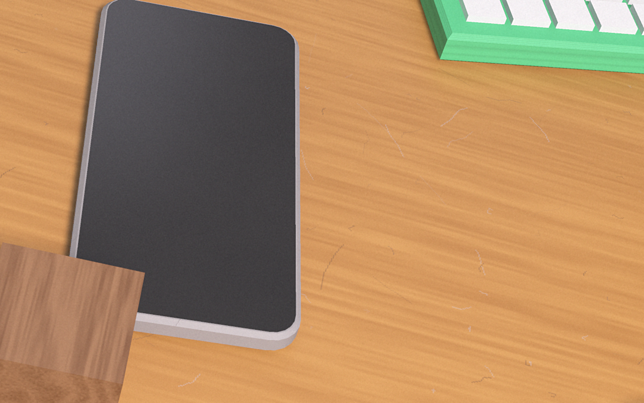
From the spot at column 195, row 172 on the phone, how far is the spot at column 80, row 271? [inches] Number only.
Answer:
3.7
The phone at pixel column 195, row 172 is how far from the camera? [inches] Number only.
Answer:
21.3
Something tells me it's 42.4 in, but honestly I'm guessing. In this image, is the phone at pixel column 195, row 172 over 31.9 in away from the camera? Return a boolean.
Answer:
False
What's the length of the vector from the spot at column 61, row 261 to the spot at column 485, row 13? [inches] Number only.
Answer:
9.4
